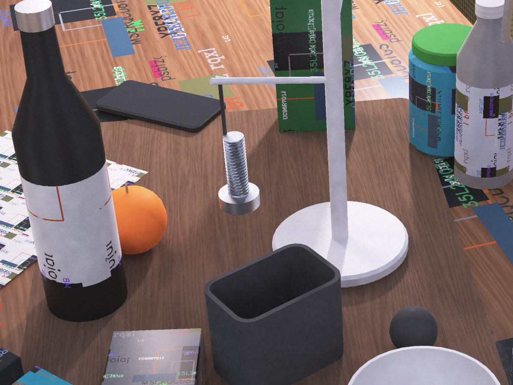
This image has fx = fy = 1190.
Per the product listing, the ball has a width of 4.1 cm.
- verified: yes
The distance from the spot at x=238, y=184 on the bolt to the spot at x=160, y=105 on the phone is 38.3 cm.
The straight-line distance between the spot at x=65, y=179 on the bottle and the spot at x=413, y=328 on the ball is 32.4 cm.
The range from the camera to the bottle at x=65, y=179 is 102.1 cm.
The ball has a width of 4.1 cm.
